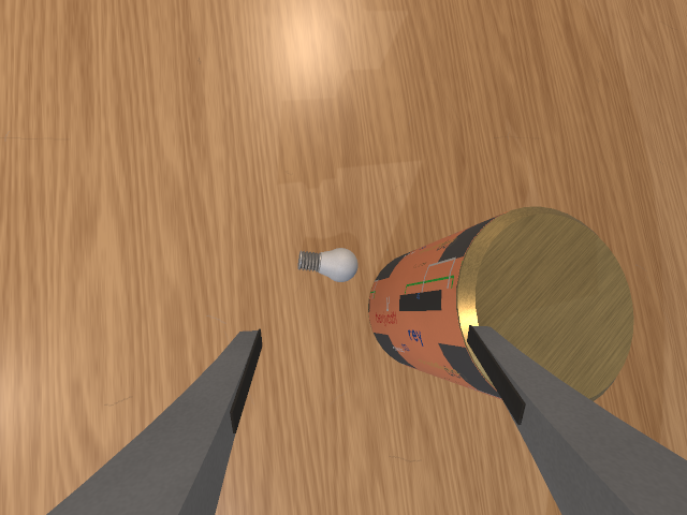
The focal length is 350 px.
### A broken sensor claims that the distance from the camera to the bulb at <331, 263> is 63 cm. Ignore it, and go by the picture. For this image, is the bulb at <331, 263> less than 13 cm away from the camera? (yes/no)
No

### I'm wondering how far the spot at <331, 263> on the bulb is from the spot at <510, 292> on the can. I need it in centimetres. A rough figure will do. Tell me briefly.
Approximately 10 cm.

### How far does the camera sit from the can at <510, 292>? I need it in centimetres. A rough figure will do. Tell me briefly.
Roughly 12 cm from the viewpoint.

